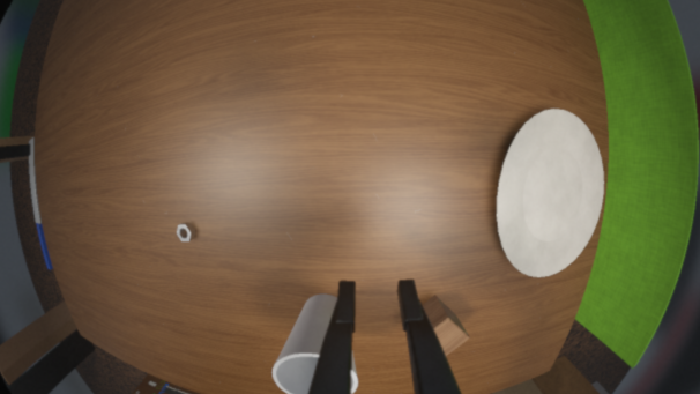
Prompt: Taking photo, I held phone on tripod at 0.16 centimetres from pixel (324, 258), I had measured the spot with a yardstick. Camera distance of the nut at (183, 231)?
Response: 23 centimetres

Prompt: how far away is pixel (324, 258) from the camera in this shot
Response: Roughly 24 centimetres. The 0.16 centimetres figure must have the wrong number or unit.

